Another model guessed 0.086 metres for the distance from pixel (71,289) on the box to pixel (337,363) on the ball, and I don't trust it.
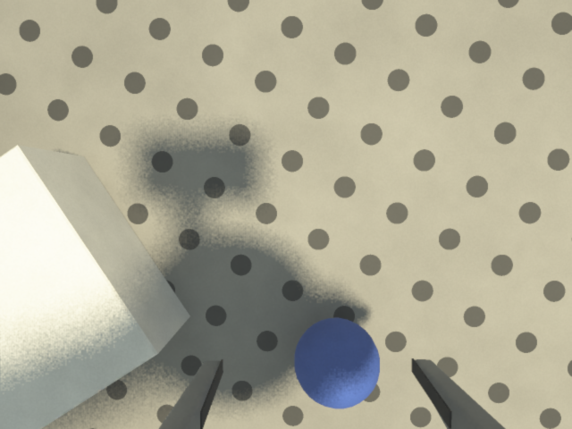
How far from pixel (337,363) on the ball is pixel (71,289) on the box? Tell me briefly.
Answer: My estimate is 0.112 metres.
